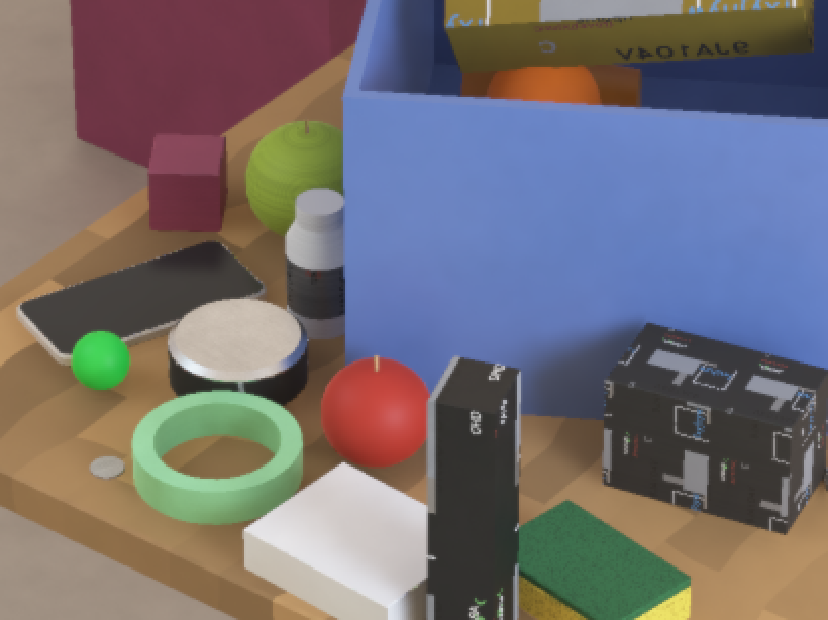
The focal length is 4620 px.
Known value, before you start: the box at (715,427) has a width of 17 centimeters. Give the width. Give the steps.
True size: about 17.0 cm (from the question)
No estimate is needed, so the answer is 17.0 cm.
